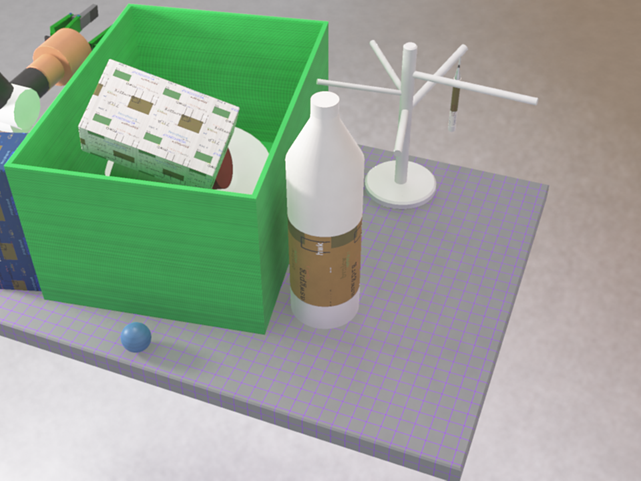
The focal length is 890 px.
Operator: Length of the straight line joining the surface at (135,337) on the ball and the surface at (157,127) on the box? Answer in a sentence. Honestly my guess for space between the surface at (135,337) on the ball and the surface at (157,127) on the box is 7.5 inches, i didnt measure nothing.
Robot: In the real scene, the surface at (135,337) on the ball and the surface at (157,127) on the box are separated by 10 inches, point to point.
